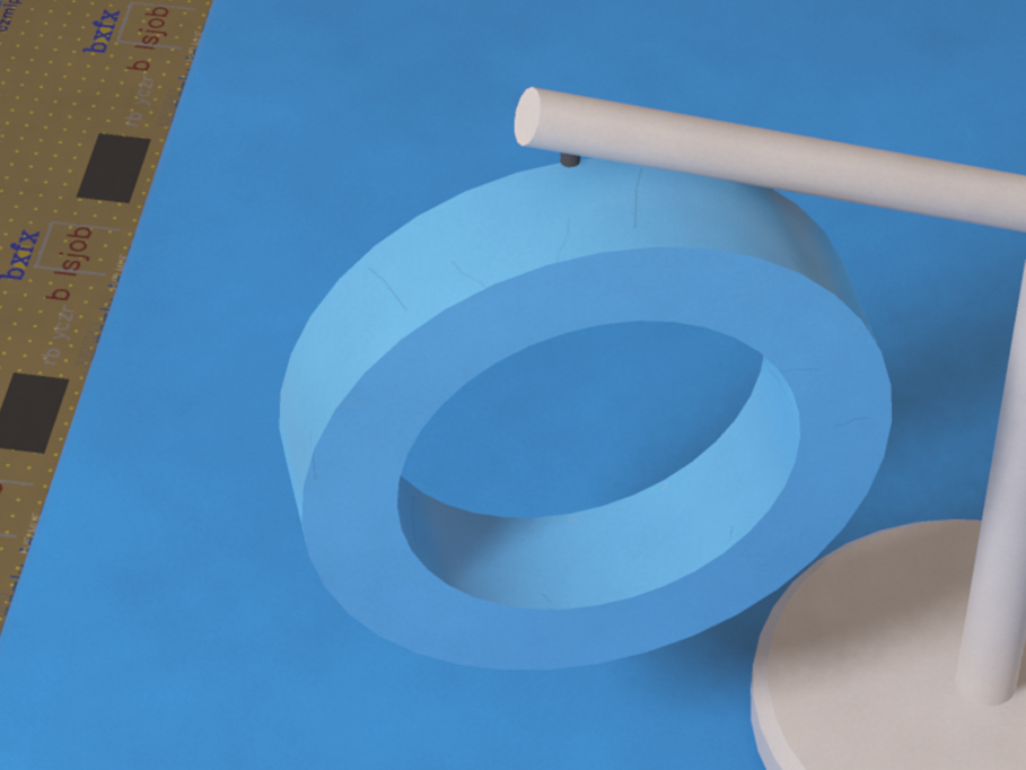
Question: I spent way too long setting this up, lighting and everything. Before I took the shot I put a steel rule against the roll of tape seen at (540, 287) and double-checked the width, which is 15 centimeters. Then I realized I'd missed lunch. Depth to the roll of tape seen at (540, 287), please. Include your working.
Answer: True size ~ 15.0 cm (given)
Endpoints: (291, 482), (876, 341)
Size in pixels = sqrt((876 - 291)**2 + (482 - 341)**2) = 602 px
Focal length ~ 3410 px
Distance from the camera = focal length * true size / size in pixels = 3410 * 15.0 / 602 = 85.0 cm
